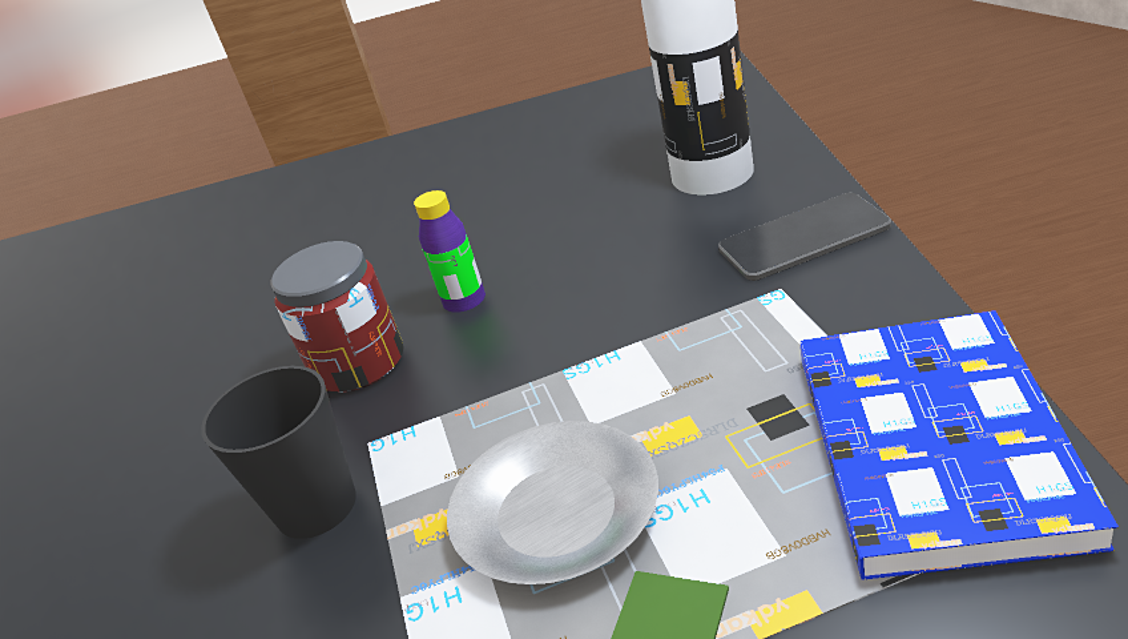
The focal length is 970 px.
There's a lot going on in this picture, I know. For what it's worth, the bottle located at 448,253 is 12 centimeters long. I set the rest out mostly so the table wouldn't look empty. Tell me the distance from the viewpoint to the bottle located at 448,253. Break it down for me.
Physical size = 12.0 cm, as given
Endpoints: (427, 192), (466, 309)
Apparent size = √((466 - 427)² + (309 - 192)²) = 123 px
Distance = focal length × physical size / apparent size = 970 × 12.0 / 123 = 94.6 cm
